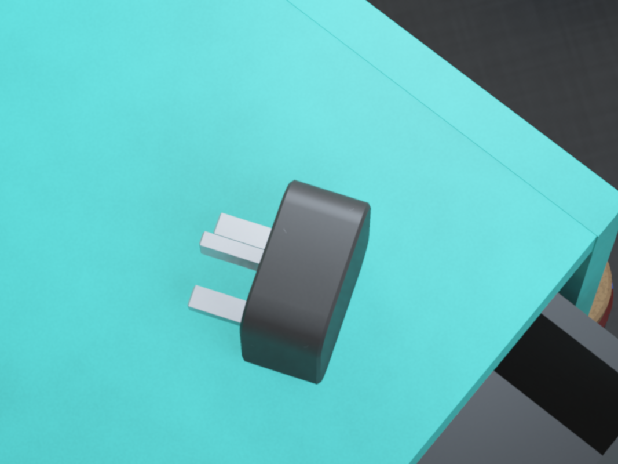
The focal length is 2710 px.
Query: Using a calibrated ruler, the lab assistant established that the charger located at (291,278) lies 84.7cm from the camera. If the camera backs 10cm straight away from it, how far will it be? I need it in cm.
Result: 94.7
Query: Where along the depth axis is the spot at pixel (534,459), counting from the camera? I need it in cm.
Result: 103.8
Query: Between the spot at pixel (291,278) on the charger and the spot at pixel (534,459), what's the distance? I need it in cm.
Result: 22.4
